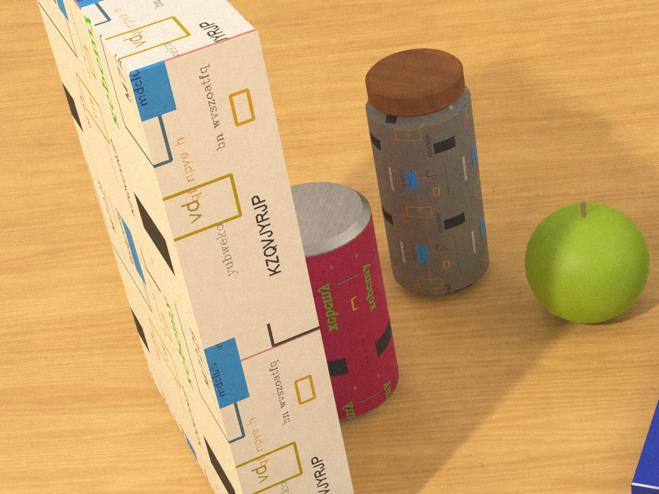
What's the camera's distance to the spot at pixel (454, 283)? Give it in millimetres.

Approximately 851 mm.

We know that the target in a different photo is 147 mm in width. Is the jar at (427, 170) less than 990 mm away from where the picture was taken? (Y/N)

Y.

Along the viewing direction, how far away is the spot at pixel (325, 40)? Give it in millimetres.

Approximately 1165 mm.

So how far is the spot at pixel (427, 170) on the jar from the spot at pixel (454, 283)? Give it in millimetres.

Approximately 83 mm.

